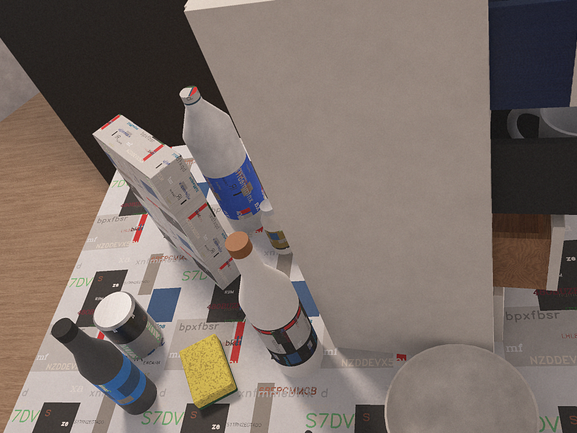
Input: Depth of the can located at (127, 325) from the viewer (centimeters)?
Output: 91.6 centimeters.
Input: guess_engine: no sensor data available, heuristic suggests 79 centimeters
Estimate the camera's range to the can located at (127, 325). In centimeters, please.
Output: 91.6 centimeters.
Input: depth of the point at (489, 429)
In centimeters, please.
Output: 75.4 centimeters.
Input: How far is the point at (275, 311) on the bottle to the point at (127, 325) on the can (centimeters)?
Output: 29.9 centimeters.
